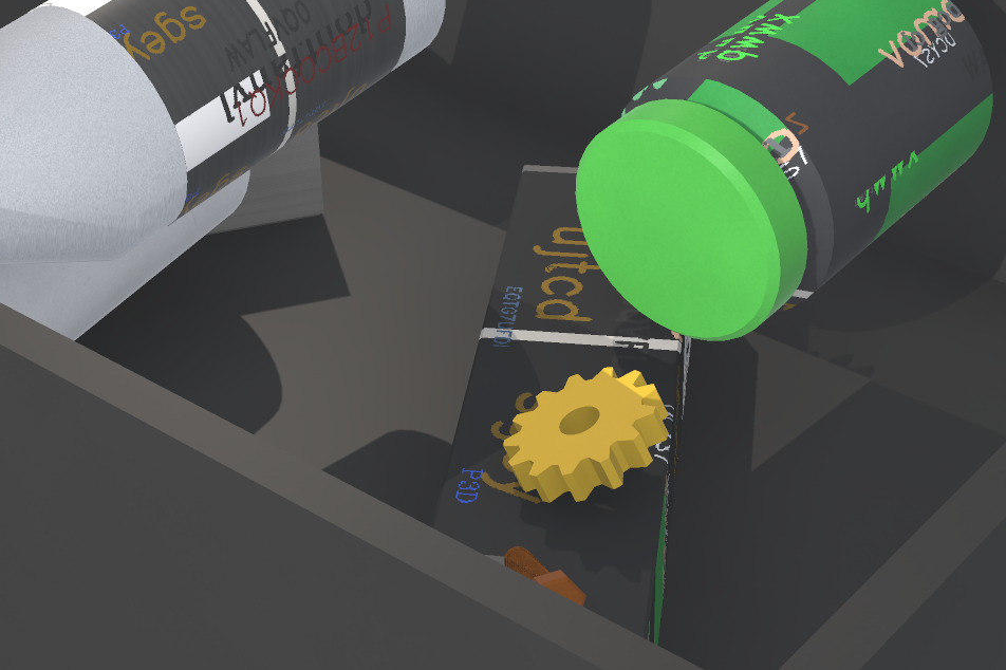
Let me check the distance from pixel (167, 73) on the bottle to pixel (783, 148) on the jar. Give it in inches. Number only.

5.5

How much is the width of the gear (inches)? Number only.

1.4

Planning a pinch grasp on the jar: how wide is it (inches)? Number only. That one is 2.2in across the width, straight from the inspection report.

2.2

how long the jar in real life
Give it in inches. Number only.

4

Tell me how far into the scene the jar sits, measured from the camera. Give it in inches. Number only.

17.7

